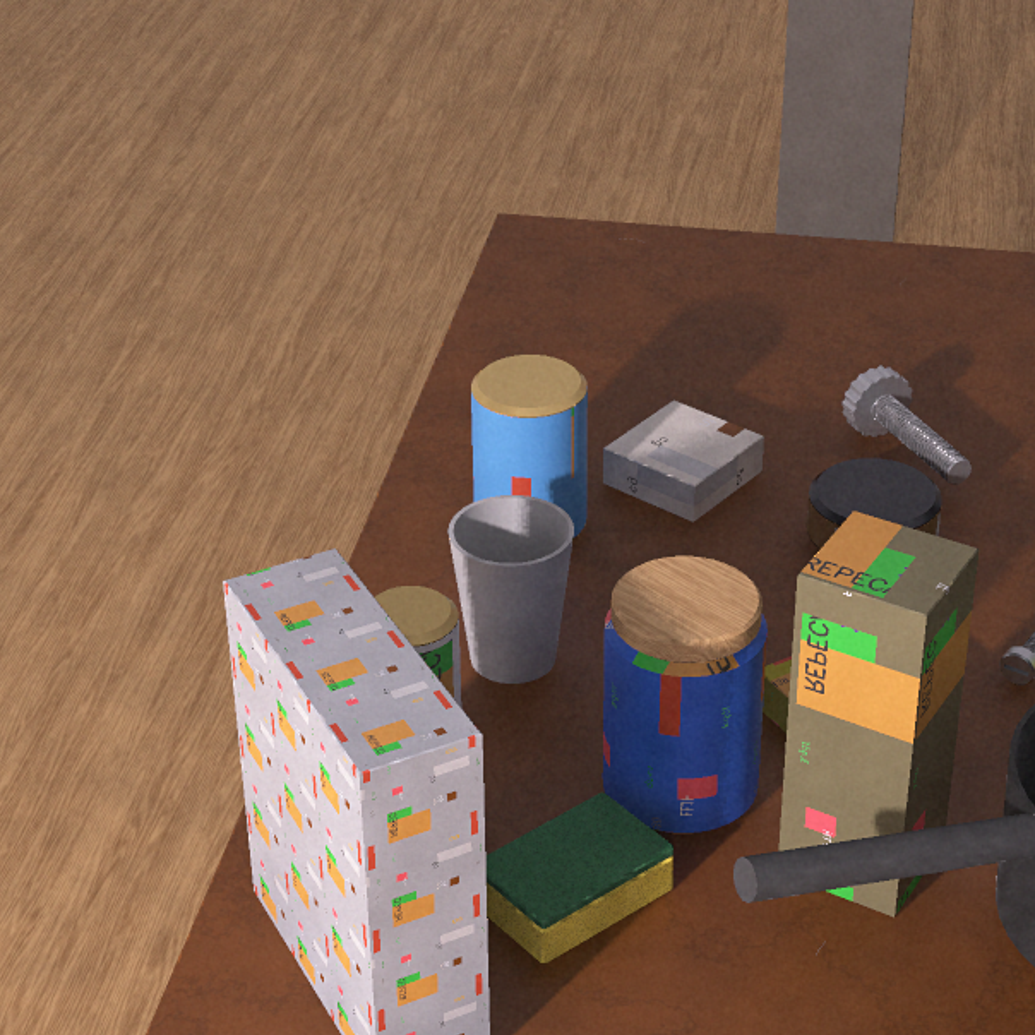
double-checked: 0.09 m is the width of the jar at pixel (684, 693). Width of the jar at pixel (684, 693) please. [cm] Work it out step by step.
Physical span = 9.0 cm (your figure)
So the width is 9.0 cm.
